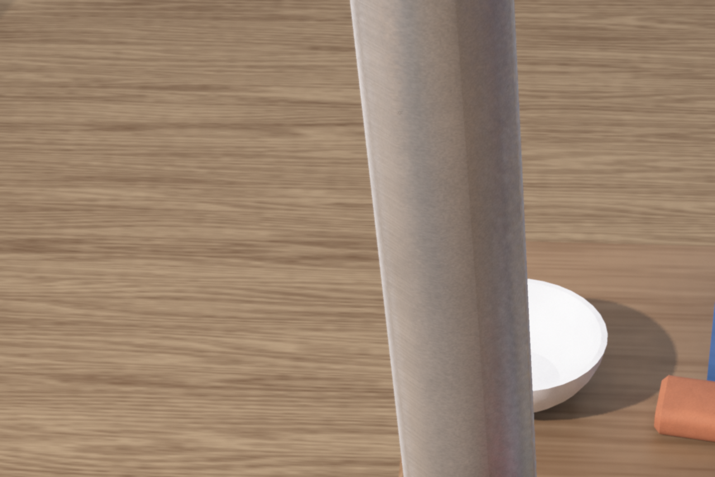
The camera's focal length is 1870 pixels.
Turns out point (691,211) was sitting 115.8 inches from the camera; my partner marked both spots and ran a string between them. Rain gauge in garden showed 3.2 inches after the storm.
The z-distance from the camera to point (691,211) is 115.8 inches.
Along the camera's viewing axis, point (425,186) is 26.9 inches out.
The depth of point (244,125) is 125.7 inches.
